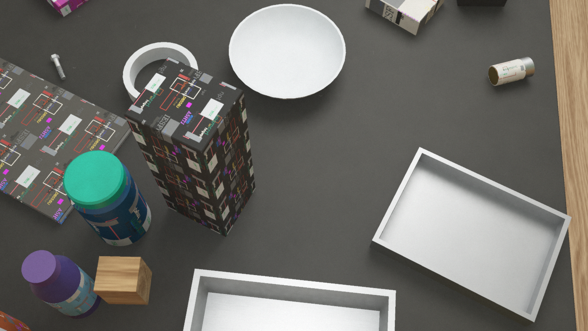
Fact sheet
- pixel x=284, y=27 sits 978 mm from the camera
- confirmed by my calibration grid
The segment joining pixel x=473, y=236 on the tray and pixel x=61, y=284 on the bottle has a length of 545 mm.
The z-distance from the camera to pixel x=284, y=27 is 978 mm.
